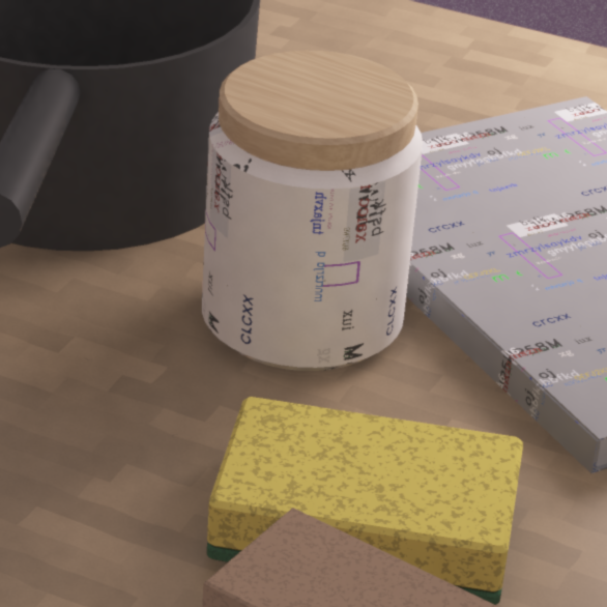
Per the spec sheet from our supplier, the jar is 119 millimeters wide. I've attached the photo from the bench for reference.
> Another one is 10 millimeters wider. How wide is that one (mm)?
129 millimeters
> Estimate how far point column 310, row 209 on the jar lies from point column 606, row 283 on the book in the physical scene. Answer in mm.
approx. 224 millimeters
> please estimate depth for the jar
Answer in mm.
approx. 1164 millimeters
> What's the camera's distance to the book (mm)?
approx. 1279 millimeters
